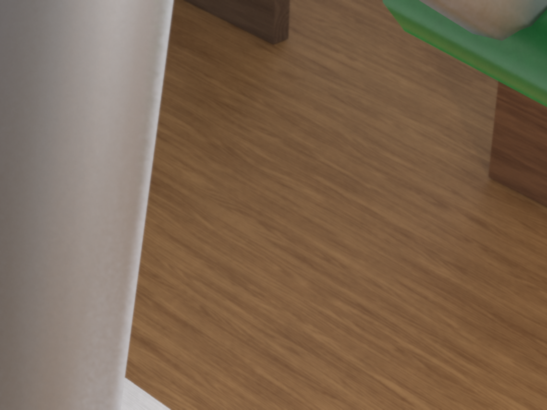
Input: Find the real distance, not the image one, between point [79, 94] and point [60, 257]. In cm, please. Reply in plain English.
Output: About 4.6 cm apart.
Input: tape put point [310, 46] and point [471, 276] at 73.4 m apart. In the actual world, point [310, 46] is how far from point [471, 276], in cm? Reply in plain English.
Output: 73.4 m can't be right. It looks like about 73.4 cm.
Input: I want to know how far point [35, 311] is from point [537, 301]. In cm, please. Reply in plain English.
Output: ~203.3 cm
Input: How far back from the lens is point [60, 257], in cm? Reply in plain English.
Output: I'd estimate 48.3 cm.
